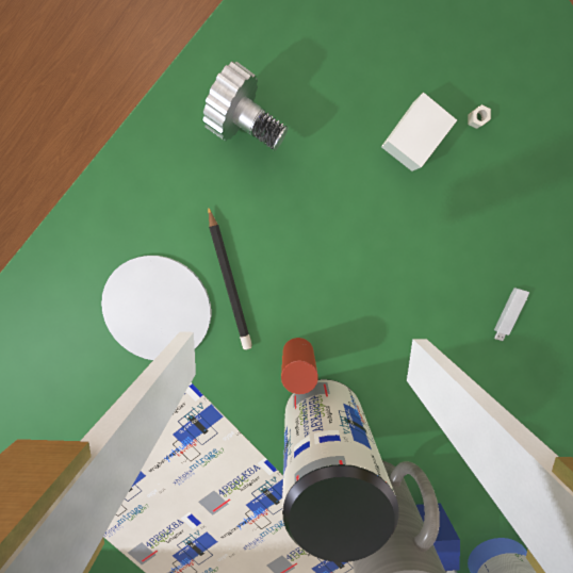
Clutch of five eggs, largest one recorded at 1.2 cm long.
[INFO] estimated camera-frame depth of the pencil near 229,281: 25.7 cm
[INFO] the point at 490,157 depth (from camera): 24.1 cm
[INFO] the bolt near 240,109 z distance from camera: 20.5 cm
